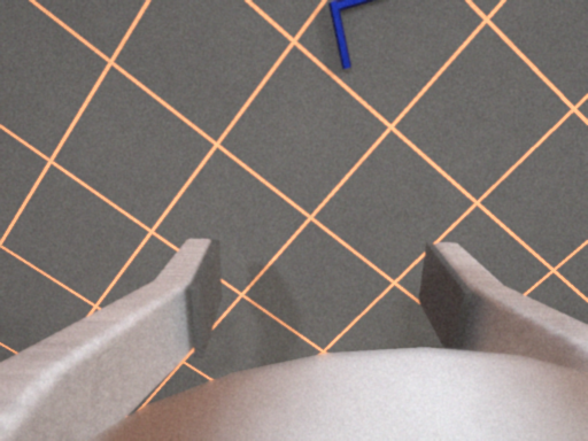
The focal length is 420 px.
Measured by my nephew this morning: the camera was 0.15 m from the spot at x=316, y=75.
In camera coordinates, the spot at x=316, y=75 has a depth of 0.15 m.
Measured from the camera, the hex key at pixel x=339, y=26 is 0.142 m away.
